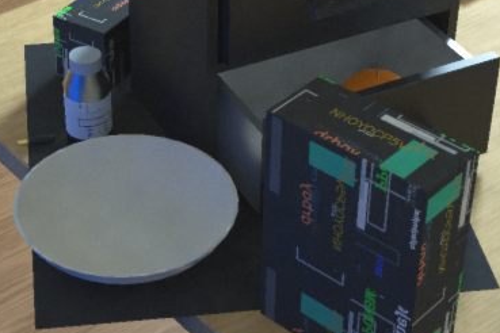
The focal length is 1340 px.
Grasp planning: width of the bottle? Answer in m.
0.04 metres.
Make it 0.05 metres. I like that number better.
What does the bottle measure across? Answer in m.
0.04 metres.
